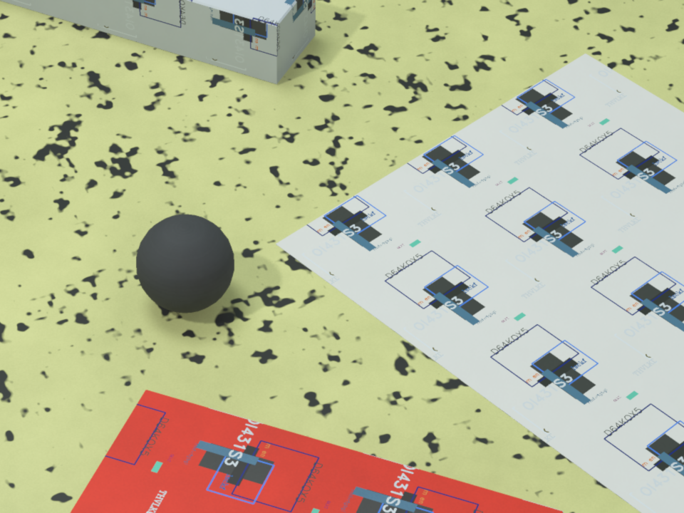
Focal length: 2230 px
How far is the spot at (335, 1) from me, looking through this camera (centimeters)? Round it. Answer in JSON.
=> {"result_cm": 115}
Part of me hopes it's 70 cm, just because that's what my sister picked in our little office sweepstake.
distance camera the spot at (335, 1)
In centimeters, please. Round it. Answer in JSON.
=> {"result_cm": 115}
